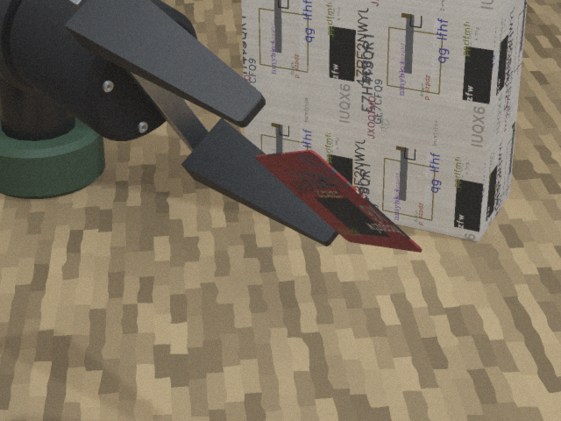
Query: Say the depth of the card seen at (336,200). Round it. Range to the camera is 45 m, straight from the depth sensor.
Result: That 45 m doesn't fit this picture. I'd estimate 45 centimeters.
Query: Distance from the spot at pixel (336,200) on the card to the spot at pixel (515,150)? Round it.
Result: 41 centimeters
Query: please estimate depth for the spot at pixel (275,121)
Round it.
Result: 74 centimeters
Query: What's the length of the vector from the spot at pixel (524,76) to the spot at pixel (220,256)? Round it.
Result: 36 centimeters
